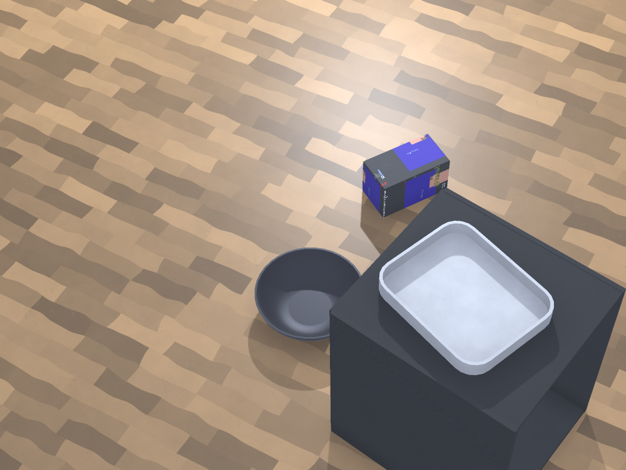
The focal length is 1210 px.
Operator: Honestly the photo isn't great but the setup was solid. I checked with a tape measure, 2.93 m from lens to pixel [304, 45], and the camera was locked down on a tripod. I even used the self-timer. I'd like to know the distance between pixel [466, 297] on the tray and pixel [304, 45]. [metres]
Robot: It comes to 1.13 m.
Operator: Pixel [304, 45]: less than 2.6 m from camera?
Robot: No
